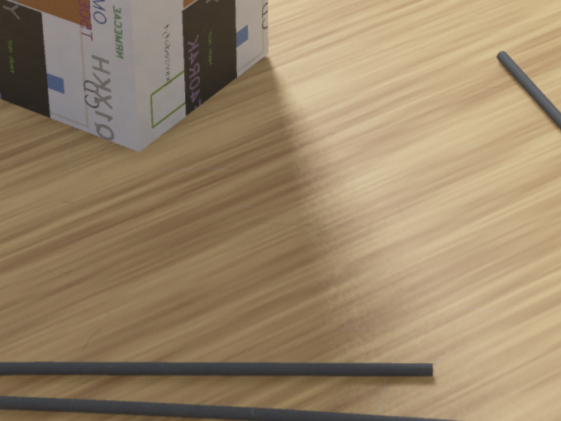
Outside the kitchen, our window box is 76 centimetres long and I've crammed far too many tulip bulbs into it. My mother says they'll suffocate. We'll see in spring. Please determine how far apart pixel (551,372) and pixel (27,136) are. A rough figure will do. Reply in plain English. Close to 16 centimetres.
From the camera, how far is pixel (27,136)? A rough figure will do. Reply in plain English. Looks like 54 centimetres.
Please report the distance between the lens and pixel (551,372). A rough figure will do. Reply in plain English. Roughly 46 centimetres from the viewpoint.
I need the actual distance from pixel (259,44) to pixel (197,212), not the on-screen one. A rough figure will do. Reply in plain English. Close to 7 centimetres.
